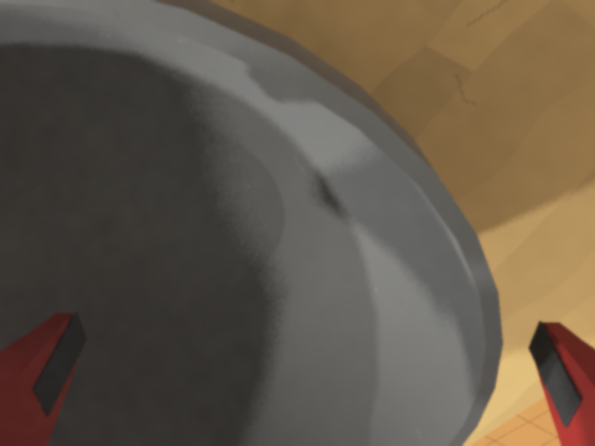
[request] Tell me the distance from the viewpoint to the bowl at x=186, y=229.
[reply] About 15.3 cm
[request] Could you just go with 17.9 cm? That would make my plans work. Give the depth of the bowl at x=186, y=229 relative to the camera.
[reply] About 15.3 cm
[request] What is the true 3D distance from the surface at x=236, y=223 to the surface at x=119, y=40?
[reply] About 6.4 cm
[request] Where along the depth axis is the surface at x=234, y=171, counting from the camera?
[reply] About 14 cm
